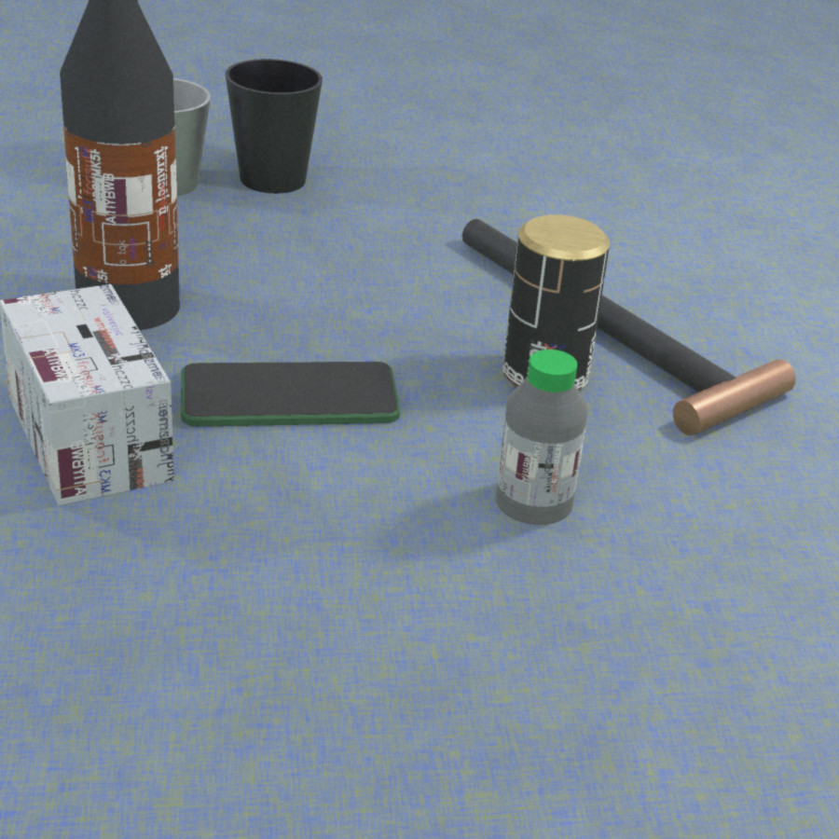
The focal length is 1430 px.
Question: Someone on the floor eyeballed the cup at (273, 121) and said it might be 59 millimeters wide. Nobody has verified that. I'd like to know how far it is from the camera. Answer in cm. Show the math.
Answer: Actual size ≈ 7.1 cm
Edges: (232, 126), (314, 126)
Size in pixels = 314 - 232 = 82 px
Distance from the camera = focal length · actual size / size in pixels = 1430 · 7.1 / 82 = 123.8 cm
